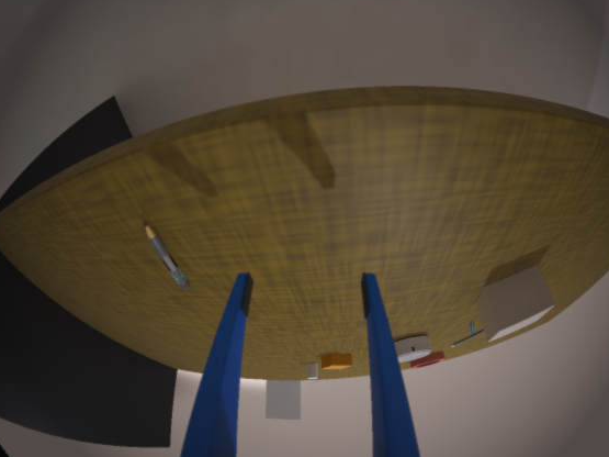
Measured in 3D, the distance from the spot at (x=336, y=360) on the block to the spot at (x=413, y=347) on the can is 0.153 metres.
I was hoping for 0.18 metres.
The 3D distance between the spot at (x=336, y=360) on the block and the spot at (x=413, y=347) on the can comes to 0.153 metres.
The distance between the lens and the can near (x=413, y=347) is 0.364 metres.
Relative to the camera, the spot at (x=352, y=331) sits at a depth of 0.335 metres.
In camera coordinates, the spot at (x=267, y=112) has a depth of 0.109 metres.
